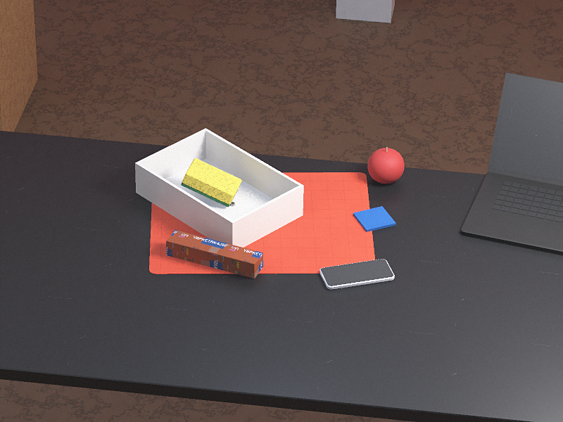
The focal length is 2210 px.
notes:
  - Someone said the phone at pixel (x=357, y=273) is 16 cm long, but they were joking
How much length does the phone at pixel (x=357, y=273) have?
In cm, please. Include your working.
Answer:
Distance: about 442.5 cm
Opposite edges: (323, 279), (391, 269)
Size in pixels = sqrt((391 - 323)^2 + (279 - 269)^2) = 69 px
Actual size = distance * size in pixels / focal length = 442.5 * 69 / 2210 = 13.8 cm
